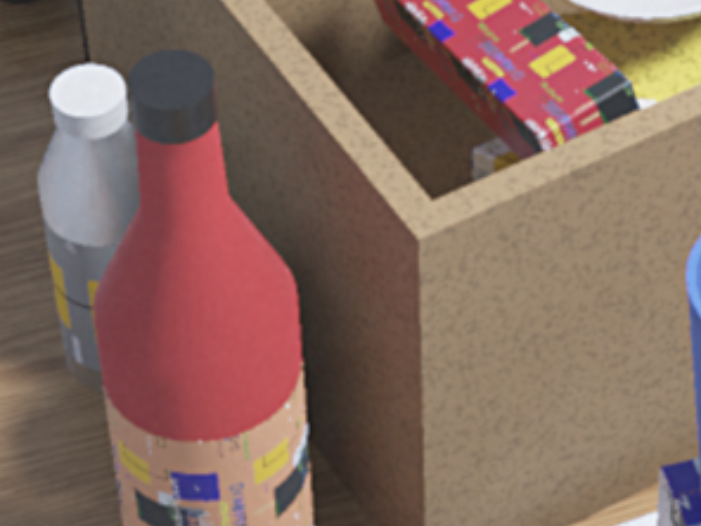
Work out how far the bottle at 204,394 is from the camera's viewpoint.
around 1.095 m

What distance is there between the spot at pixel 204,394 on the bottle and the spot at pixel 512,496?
around 0.188 m

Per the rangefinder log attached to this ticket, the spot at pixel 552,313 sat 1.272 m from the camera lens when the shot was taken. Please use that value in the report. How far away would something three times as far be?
3.816 m

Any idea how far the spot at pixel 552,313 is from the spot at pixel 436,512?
around 0.115 m

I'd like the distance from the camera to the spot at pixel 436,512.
around 1.326 m

